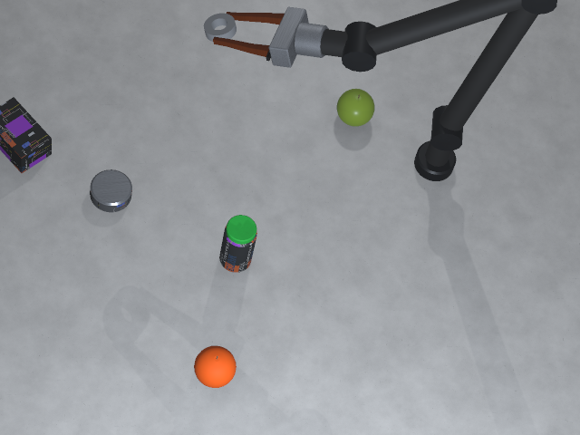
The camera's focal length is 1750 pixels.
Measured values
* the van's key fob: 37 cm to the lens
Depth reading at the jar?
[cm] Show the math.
True size ≈ 6.4 cm
Edge pixels: (222, 240), (254, 246)
Size in pixels = sqrt((254 - 222)^2 + (246 - 240)^2) = 33 px
Distance = focal length * true size / size in pixels = 1750 * 6.4 / 33 = 339.4 cm
